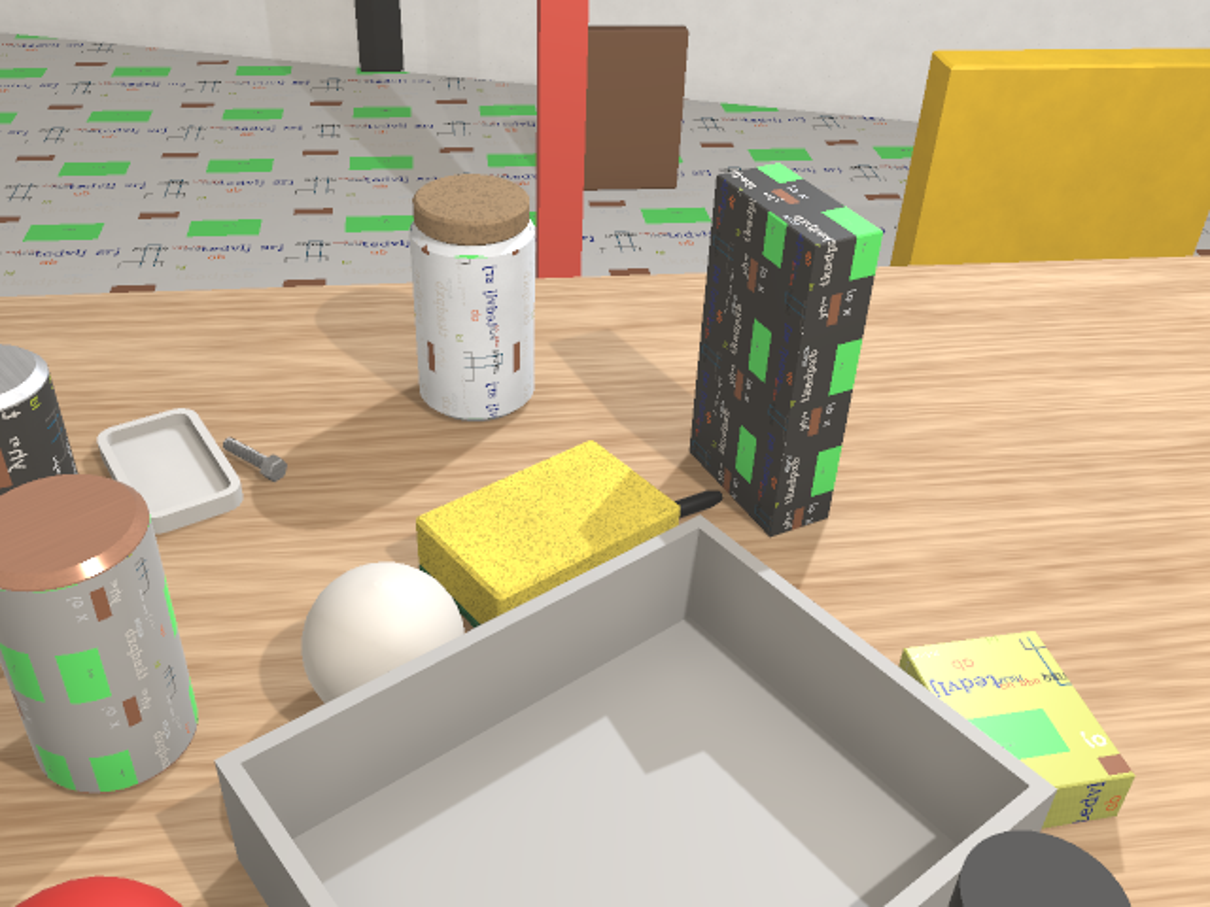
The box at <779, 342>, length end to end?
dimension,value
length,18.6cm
18.6cm
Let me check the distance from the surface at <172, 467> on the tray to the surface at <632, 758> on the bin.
31.9cm
